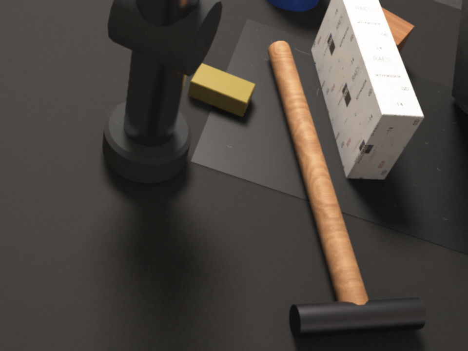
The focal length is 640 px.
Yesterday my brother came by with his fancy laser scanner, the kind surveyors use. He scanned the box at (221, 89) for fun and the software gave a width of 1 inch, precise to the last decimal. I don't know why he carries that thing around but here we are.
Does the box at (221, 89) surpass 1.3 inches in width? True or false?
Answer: False.
